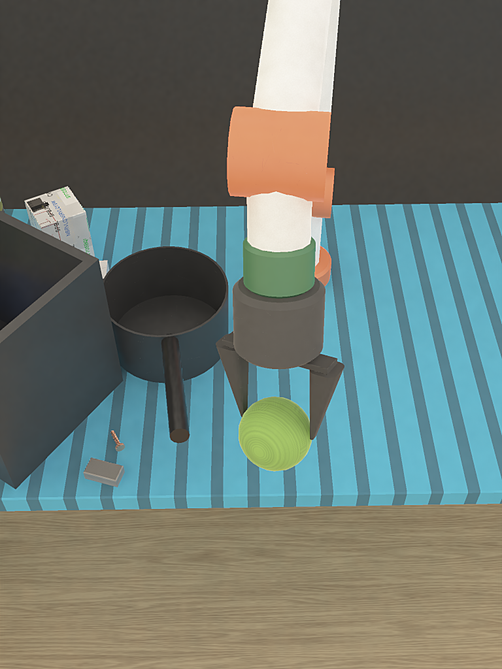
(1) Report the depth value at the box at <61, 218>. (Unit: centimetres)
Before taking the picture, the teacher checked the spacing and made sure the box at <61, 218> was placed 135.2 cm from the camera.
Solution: 135.2
